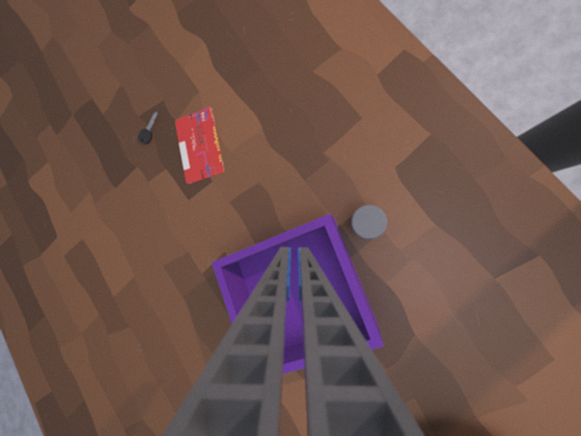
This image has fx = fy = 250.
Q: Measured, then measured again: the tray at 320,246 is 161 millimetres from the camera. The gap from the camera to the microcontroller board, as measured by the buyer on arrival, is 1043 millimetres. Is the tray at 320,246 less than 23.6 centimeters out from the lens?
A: yes
